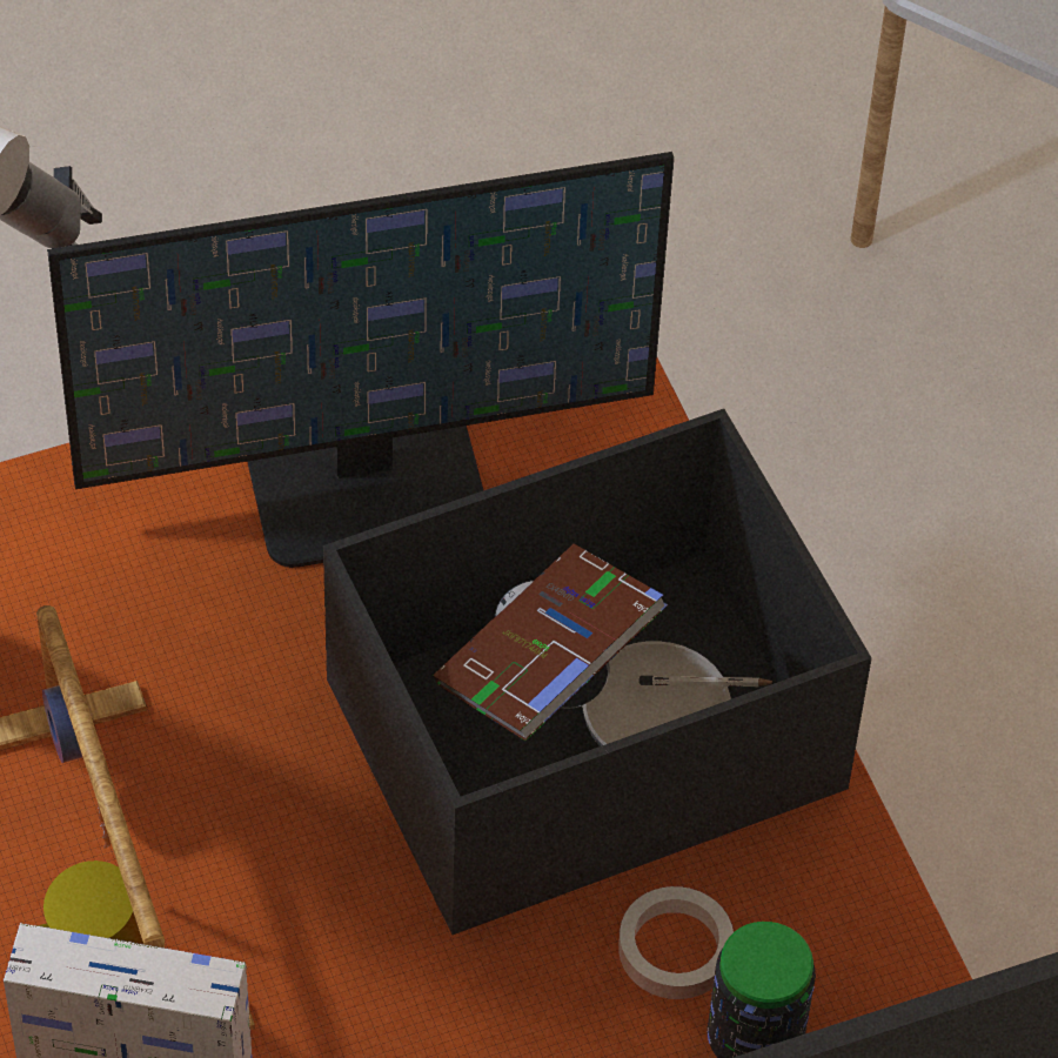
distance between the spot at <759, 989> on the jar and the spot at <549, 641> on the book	0.37 meters.
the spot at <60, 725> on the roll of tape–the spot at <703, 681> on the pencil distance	0.6 meters.
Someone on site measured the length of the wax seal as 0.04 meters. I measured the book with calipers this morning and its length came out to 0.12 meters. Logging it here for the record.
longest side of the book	0.12 meters.
